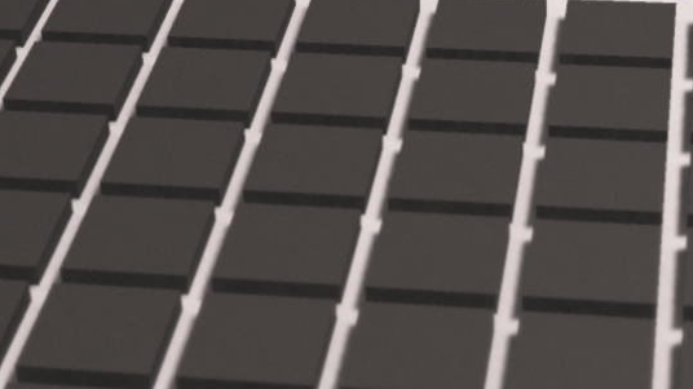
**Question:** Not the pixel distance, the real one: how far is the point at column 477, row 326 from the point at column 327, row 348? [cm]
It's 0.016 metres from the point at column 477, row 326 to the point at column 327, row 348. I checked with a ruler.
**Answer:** 1.6 centimetres

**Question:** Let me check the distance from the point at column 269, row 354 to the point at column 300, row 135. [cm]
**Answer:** 4.2 centimetres

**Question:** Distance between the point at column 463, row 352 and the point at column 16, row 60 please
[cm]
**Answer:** 8.8 centimetres

